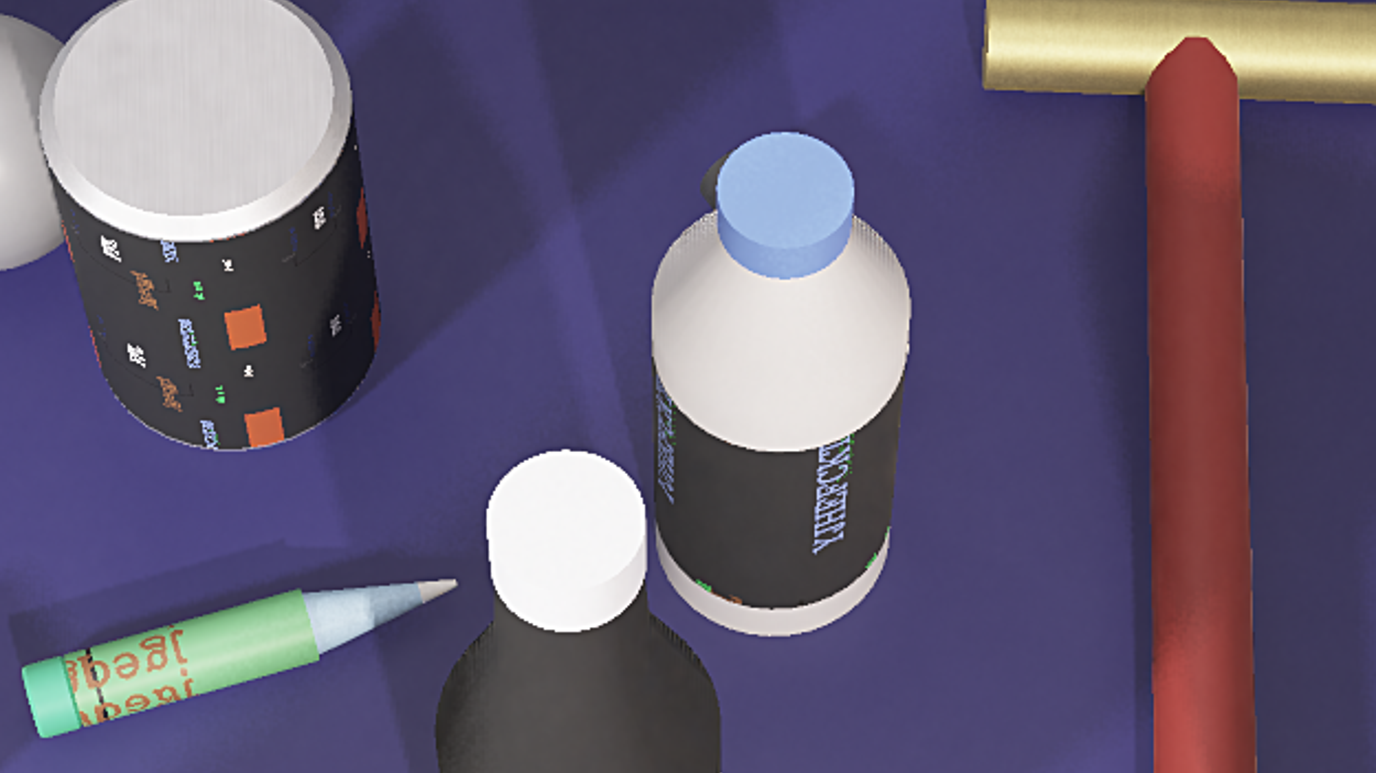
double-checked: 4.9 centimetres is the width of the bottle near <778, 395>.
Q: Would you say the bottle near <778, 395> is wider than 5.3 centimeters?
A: No
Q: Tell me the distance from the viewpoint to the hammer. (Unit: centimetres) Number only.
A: 84
